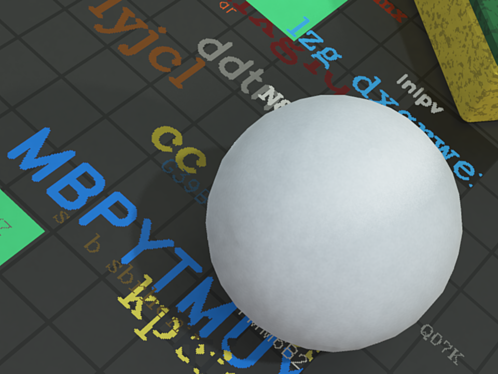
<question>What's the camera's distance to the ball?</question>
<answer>8.6 inches</answer>
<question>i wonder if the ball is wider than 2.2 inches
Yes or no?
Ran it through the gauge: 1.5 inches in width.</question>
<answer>No</answer>
